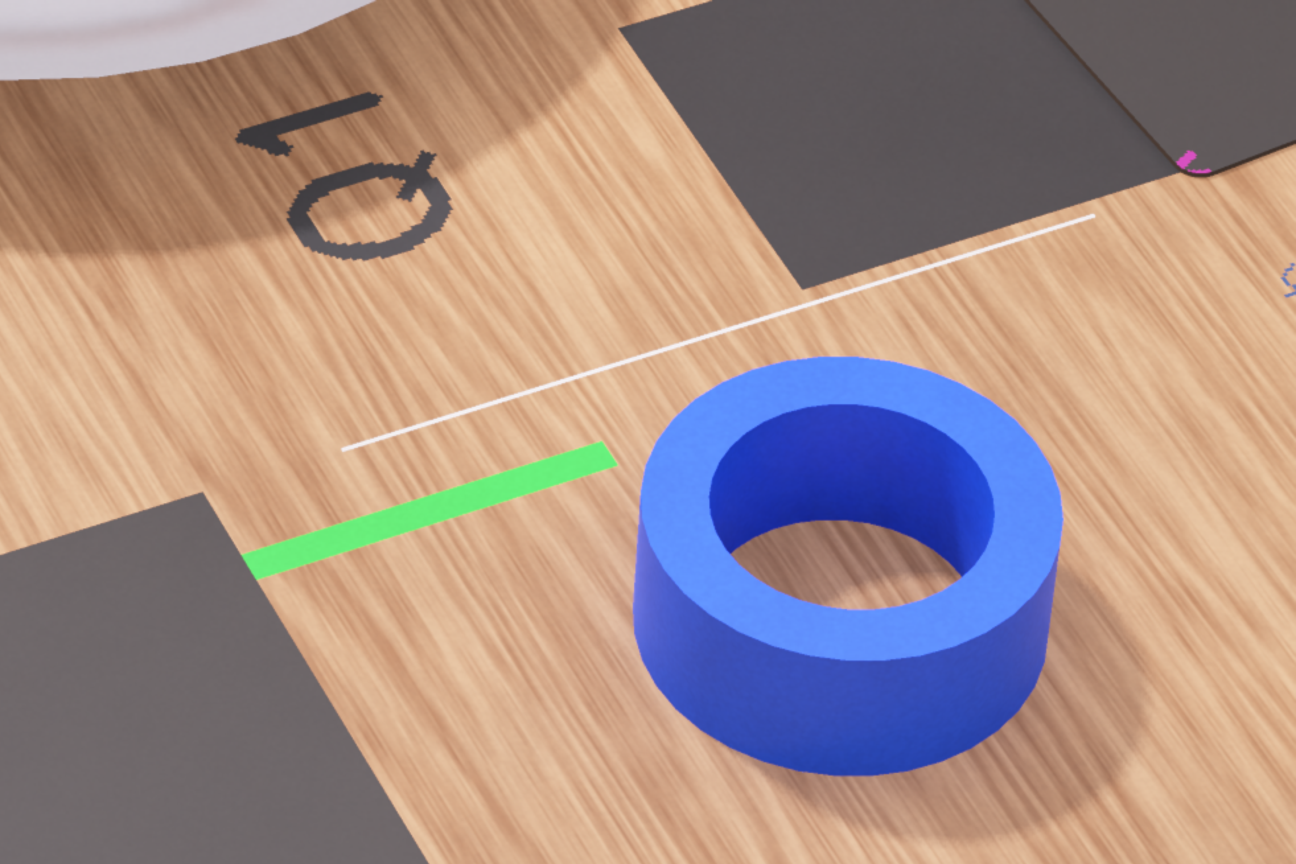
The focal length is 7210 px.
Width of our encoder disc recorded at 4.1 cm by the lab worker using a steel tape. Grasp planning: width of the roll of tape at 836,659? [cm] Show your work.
Depth ≈ 80.1 cm
Endpoints: (637, 540), (1053, 592)
Size in the image = √((1053 - 637)² + (592 - 540)²) = 419 px
True size = depth × size in the image / focal length = 80.1 × 419 / 7210 = 4.7 cm
